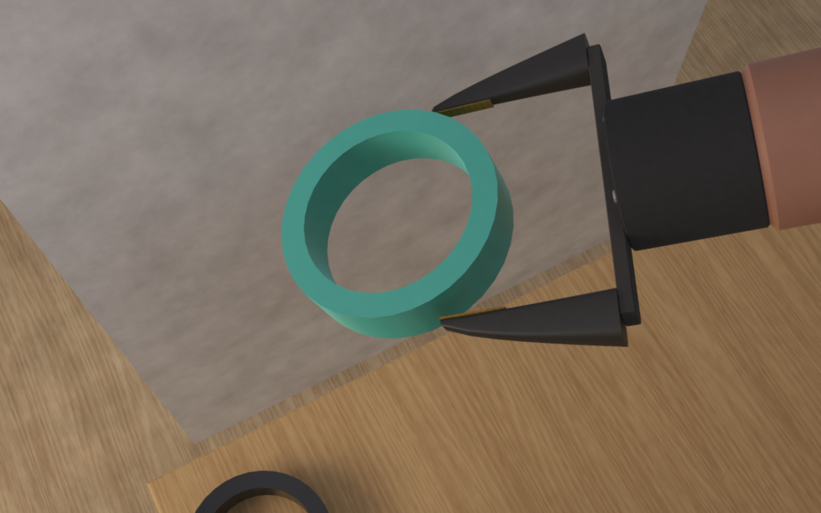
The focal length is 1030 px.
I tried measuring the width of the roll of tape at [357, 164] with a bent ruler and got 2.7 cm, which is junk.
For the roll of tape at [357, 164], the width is 9.6 cm.
